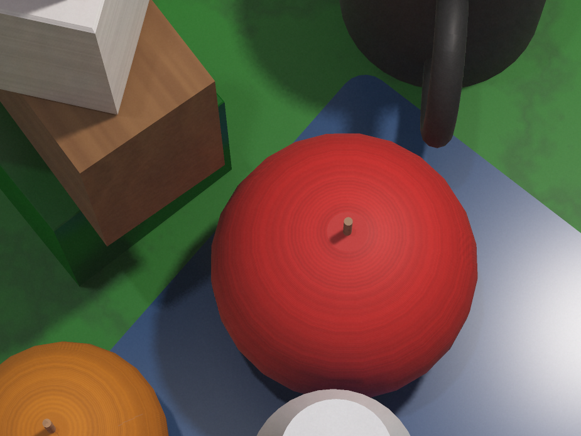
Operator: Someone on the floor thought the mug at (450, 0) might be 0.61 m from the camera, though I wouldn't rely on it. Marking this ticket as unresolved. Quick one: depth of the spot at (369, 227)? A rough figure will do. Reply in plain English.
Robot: The camera is separated from the spot at (369, 227) by 0.5 m.
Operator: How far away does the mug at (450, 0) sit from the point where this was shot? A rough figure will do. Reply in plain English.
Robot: Along the camera's viewing axis, the mug at (450, 0) is 0.52 m out.
